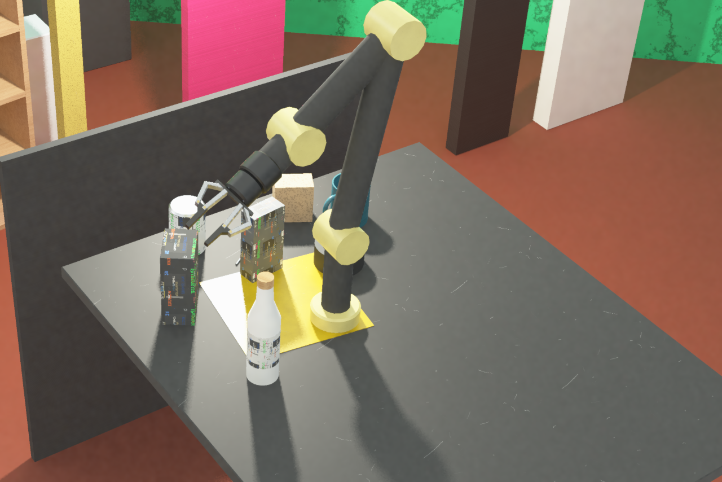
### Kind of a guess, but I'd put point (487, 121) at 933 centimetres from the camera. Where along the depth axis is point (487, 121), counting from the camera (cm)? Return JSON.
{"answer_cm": 453}

